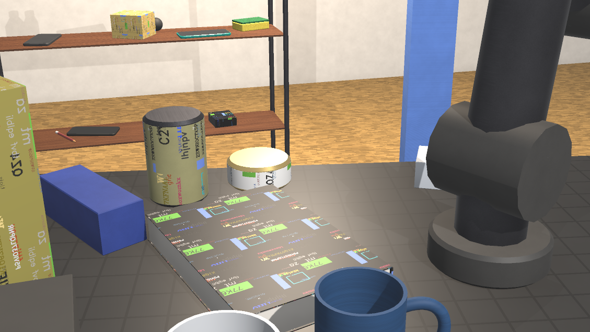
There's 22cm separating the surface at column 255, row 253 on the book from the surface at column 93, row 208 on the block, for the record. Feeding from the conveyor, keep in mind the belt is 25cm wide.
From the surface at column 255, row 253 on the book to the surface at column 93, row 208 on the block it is 22cm.
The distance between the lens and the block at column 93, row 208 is 85cm.
